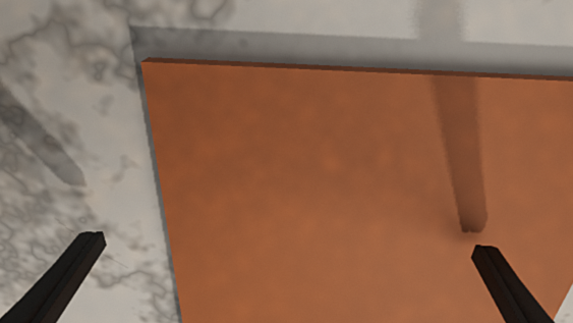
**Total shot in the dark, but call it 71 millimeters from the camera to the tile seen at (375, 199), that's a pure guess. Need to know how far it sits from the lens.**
86 millimeters

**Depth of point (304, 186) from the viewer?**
86 millimeters

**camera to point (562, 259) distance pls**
92 millimeters

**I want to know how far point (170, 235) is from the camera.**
94 millimeters

